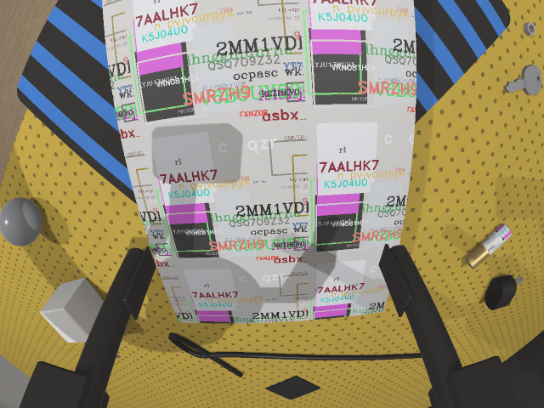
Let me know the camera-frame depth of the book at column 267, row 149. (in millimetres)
about 150mm

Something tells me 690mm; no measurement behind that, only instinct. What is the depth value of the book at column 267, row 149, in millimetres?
about 150mm

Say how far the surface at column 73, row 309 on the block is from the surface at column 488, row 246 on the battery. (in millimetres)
about 377mm

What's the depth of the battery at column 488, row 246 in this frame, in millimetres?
about 203mm

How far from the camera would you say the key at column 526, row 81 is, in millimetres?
about 145mm

